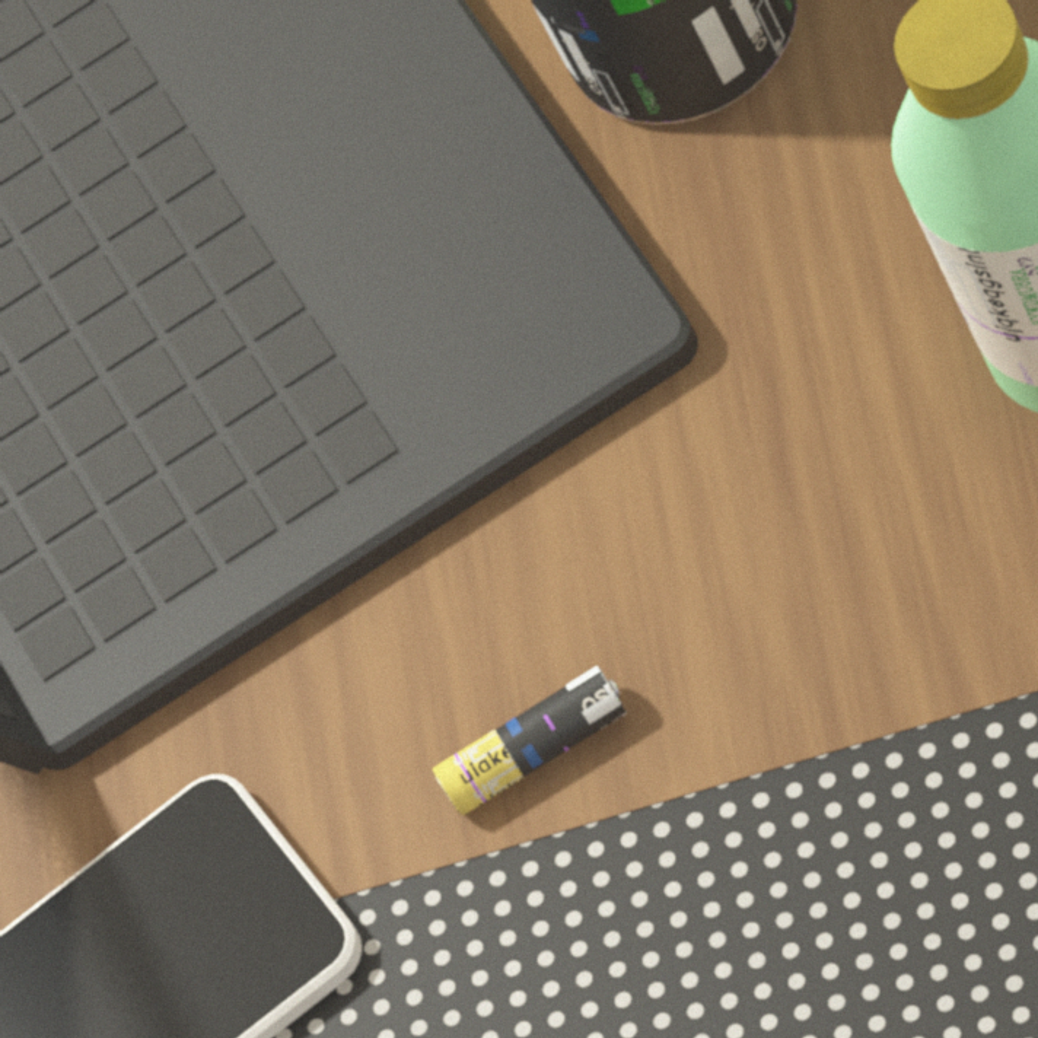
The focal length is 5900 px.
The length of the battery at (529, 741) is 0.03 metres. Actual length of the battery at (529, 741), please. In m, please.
0.03 metres.
